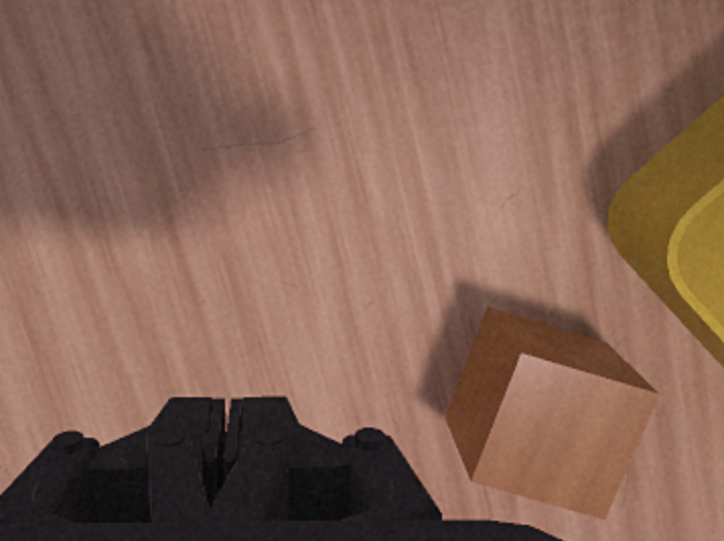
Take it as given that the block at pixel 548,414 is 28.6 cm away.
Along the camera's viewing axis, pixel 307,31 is 29.2 cm out.
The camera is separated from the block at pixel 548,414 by 28.6 cm.
